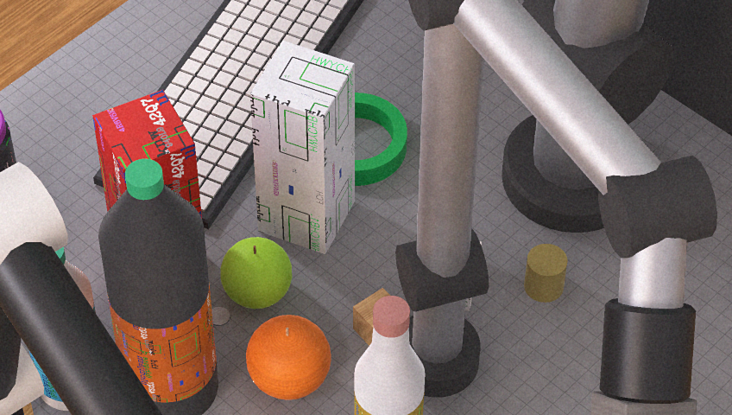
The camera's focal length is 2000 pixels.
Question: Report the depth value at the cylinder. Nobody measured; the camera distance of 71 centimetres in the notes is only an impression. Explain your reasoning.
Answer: Real size: about 3.7 cm
Endpoints: (525, 270), (565, 275)
Size in pixels = sqrt((565 - 525)^2 + (275 - 270)^2) = 40 px
Distance from the camera = focal length * real size / size in pixels = 2000 * 3.7 / 40 = 185.0 cm
